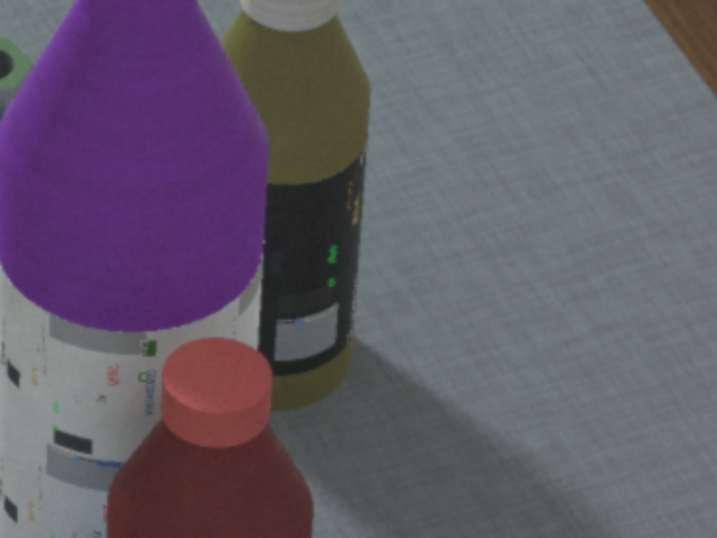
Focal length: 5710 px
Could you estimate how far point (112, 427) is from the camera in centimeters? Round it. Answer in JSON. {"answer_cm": 161}
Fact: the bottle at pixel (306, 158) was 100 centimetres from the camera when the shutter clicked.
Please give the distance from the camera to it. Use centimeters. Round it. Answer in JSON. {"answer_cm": 100}
